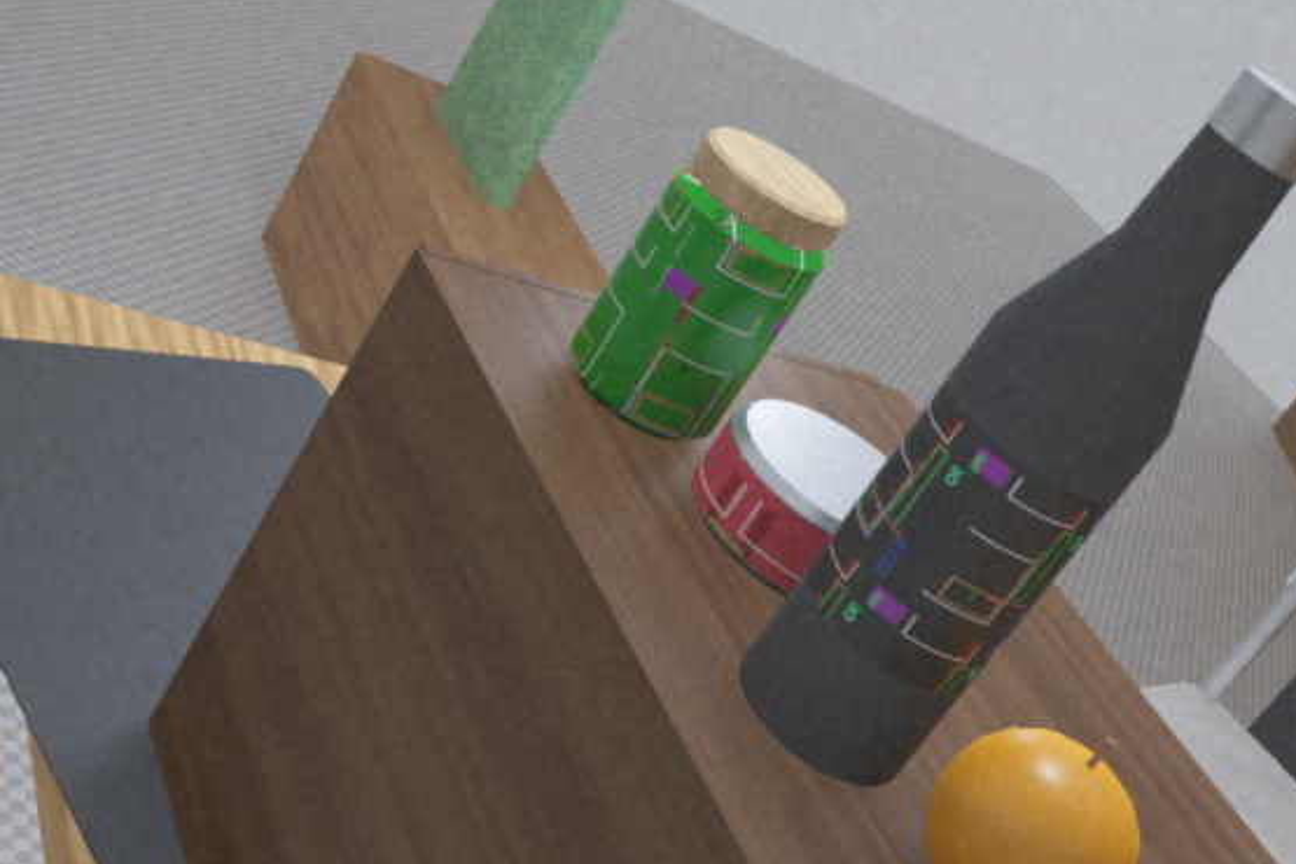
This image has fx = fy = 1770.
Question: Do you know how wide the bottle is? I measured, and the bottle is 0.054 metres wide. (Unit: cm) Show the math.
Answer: Actual size ≈ 5.4 cm (from the question)
Answer: 5.4 cm
